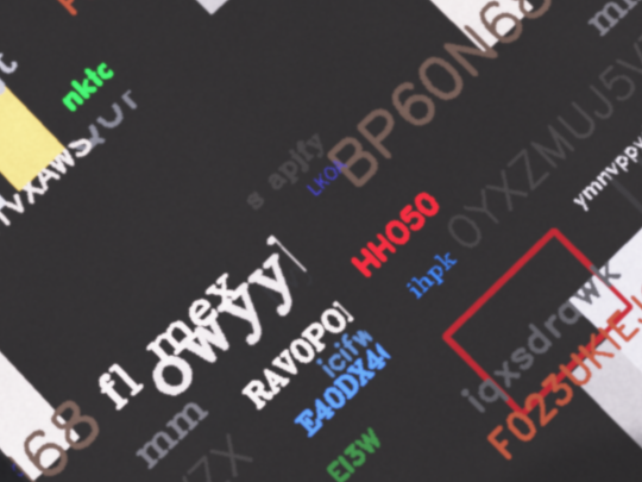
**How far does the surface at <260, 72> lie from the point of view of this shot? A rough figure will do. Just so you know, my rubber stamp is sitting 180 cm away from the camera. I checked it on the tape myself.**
32 cm

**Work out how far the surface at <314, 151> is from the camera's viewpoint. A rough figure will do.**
32 cm

